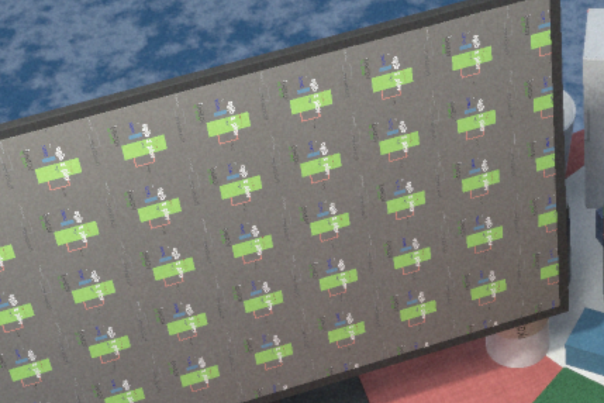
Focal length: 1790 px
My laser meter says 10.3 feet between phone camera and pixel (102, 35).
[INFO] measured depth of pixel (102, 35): 10.3 feet
